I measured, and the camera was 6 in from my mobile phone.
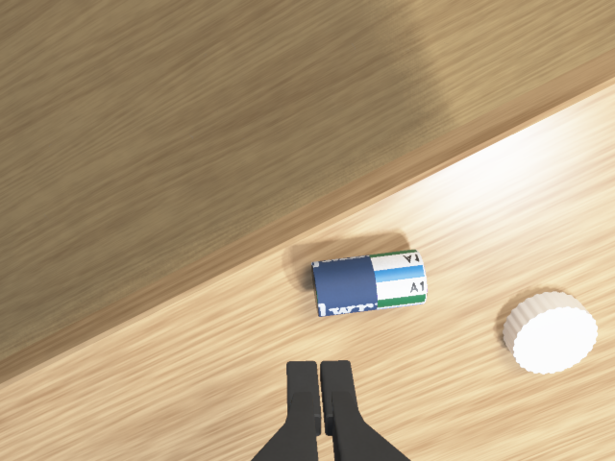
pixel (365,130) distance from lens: 48 in
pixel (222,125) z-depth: 47 in
